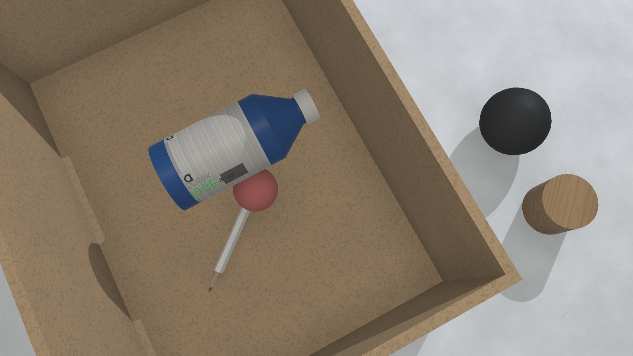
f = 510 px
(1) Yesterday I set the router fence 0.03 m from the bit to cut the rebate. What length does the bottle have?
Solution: 0.146 m
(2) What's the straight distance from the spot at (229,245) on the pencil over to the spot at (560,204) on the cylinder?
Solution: 0.315 m
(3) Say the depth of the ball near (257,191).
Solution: 0.467 m
